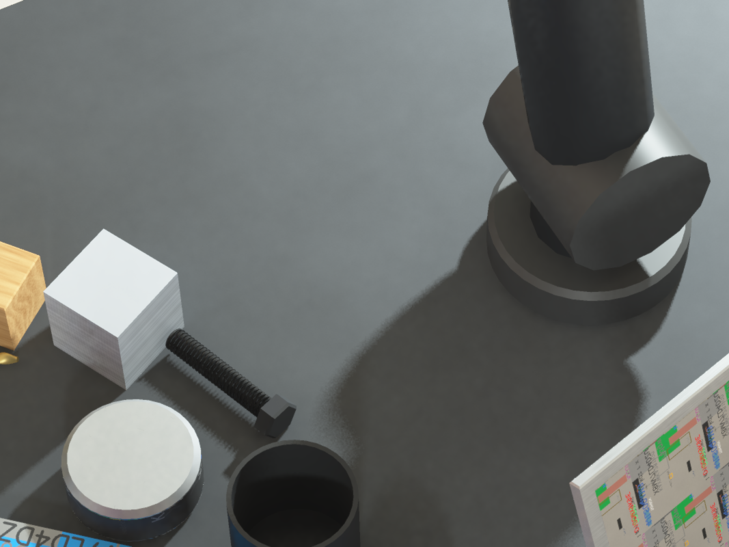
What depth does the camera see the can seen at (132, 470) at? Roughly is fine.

157cm

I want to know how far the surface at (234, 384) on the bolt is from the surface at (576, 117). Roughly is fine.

28cm

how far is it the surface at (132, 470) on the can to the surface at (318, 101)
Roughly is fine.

33cm

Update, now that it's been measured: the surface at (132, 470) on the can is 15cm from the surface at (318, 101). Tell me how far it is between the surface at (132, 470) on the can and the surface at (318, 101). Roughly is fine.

15cm

